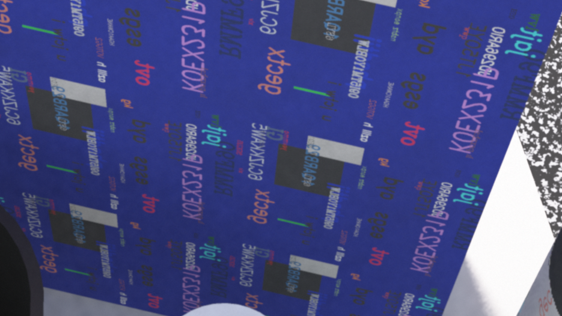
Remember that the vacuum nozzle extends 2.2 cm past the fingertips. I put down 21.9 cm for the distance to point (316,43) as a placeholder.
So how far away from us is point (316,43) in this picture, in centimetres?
29.5

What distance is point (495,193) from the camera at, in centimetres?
46.9

